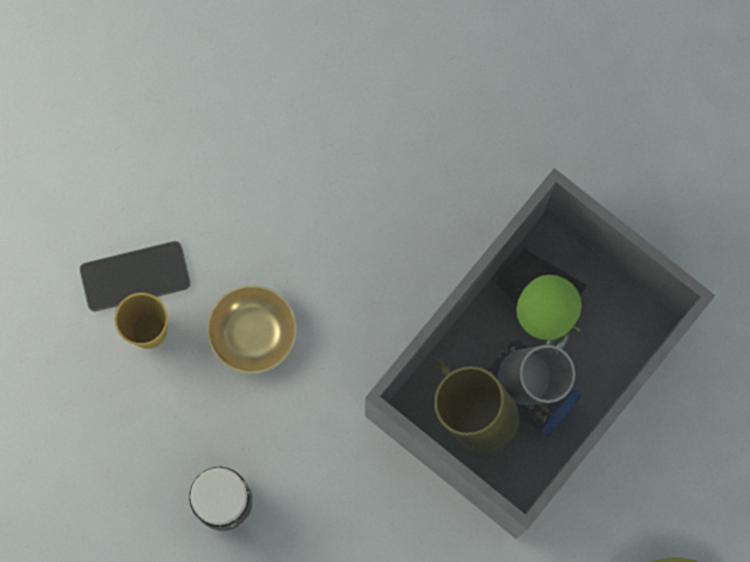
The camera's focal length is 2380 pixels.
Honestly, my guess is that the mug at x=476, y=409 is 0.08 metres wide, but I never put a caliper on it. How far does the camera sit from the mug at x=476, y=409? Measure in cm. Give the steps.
Physical size ≈ 10.7 cm
Opposite edges: (434, 405), (516, 408)
Size in pixels = √((516 − 434)² + (408 − 405)²) = 82 px
Depth = focal length × physical size ÷ size in pixels = 2380 × 10.7 ÷ 82 = 310.6 cm
